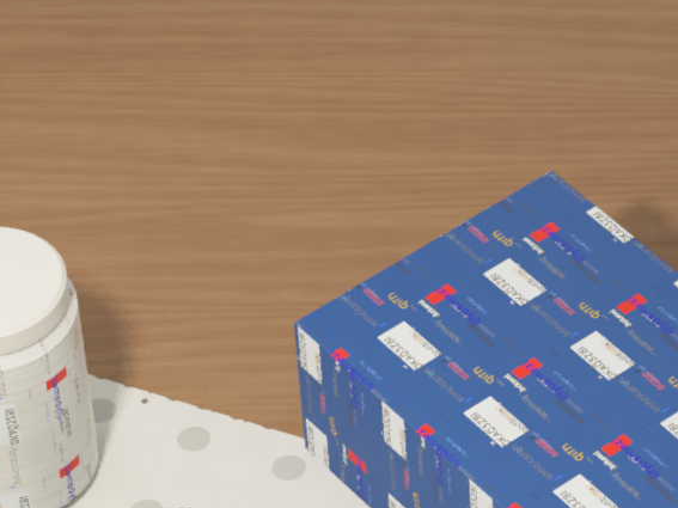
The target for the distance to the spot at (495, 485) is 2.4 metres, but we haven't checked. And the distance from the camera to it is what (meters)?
1.88 metres
